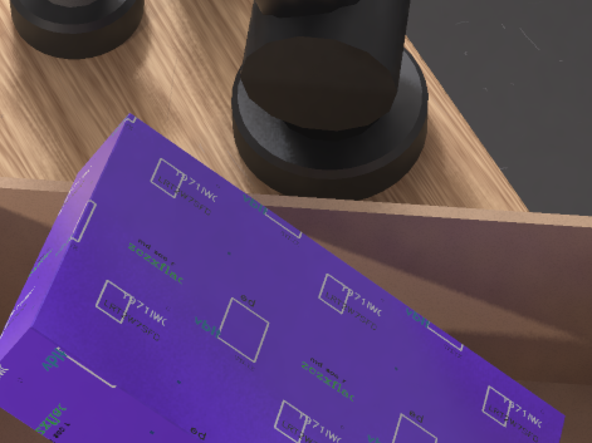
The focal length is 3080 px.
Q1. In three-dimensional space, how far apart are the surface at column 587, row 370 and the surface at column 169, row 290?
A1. 0.35 m

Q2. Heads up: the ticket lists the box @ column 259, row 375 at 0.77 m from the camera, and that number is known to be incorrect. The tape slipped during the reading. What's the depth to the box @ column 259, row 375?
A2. 1.54 m

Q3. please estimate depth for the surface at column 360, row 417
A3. 1.57 m

